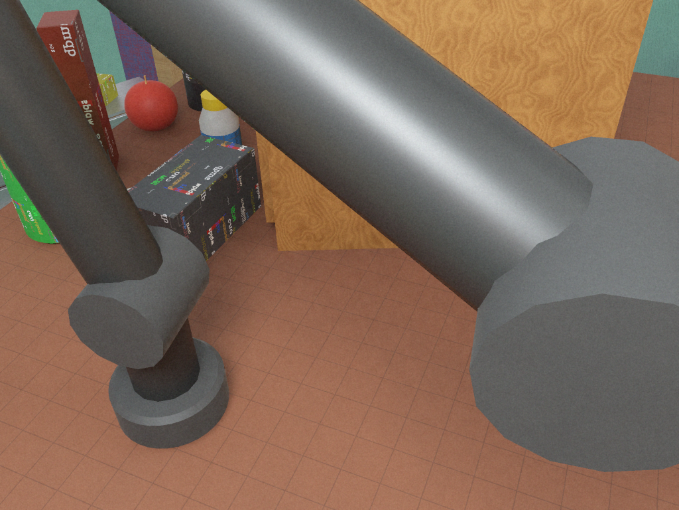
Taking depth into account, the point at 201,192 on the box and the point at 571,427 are 47 centimetres apart.
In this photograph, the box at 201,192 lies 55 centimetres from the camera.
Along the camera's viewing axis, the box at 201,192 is 55 centimetres out.
